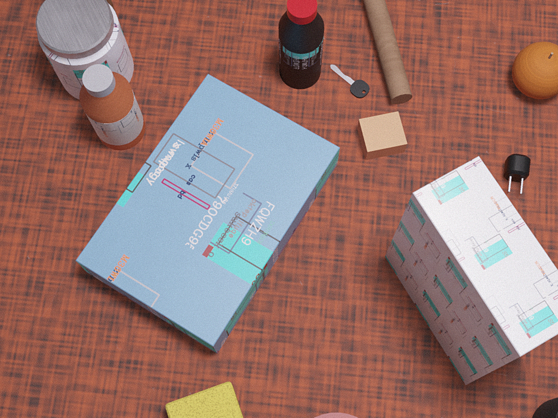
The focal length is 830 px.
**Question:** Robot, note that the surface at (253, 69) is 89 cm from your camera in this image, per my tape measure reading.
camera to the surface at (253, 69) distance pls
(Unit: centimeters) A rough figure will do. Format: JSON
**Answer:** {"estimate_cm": 89}

